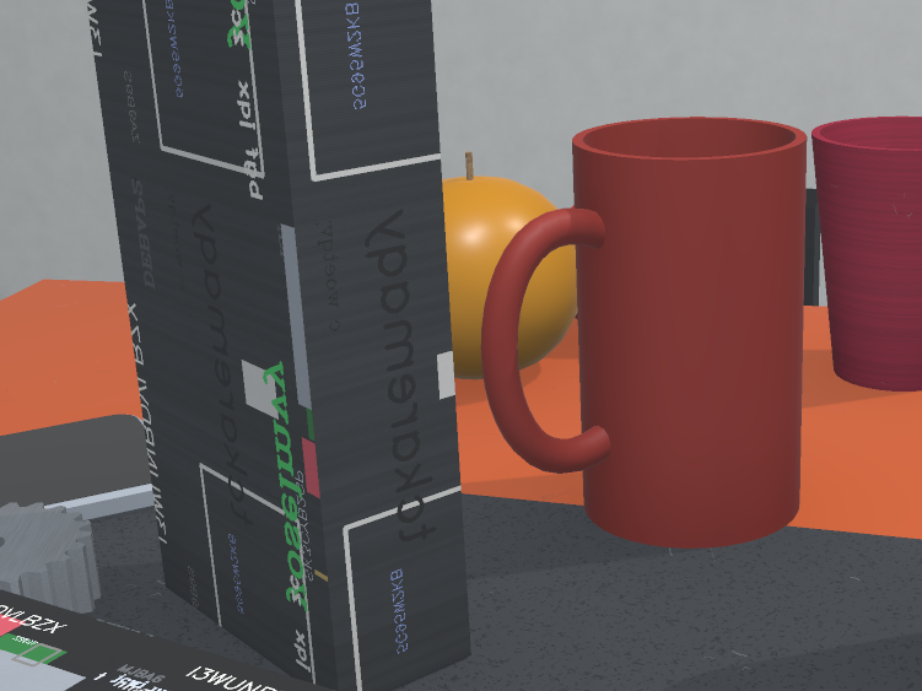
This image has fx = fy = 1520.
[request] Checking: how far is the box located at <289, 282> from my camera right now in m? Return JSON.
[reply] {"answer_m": 0.323}
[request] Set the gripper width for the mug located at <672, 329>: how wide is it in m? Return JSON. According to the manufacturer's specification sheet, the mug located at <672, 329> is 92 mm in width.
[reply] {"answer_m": 0.092}
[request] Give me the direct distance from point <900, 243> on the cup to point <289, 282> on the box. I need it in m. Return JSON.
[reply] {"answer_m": 0.268}
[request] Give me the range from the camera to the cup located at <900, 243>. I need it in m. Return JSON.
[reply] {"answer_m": 0.529}
